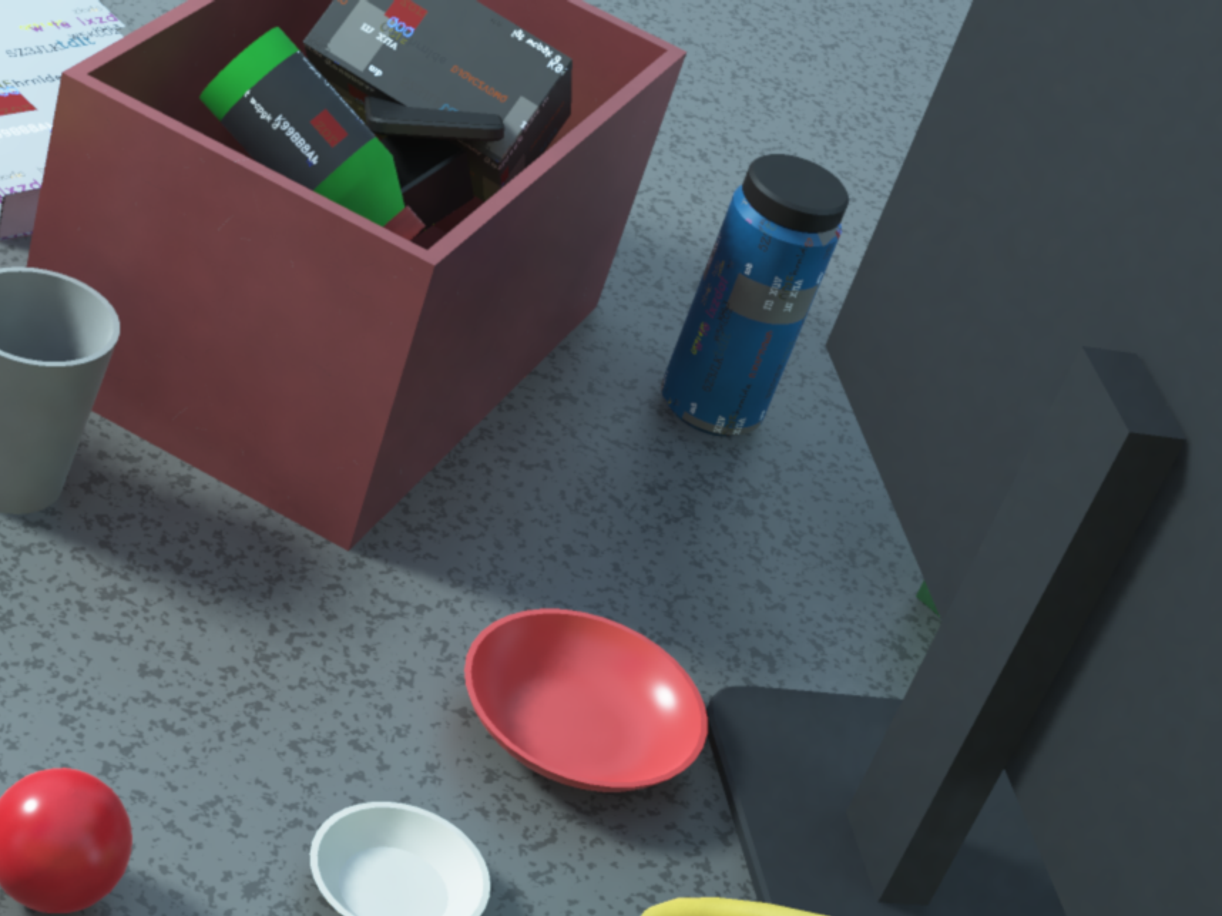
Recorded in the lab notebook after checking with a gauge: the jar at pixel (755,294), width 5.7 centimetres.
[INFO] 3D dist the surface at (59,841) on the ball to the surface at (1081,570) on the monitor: 39.9 centimetres
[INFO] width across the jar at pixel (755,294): 5.7 centimetres
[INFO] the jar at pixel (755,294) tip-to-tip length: 15.3 centimetres
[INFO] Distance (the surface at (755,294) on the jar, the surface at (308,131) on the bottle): 25.9 centimetres
